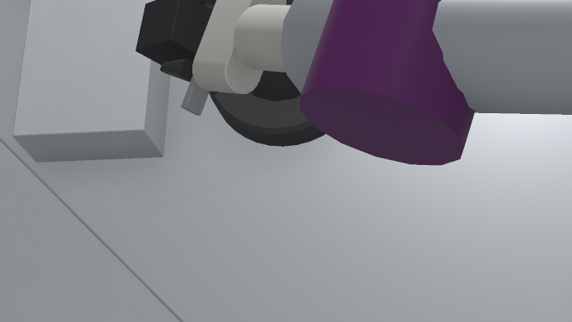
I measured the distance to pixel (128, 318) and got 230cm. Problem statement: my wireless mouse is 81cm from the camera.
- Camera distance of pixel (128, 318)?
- 230cm.
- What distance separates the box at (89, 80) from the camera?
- About 155.8cm.
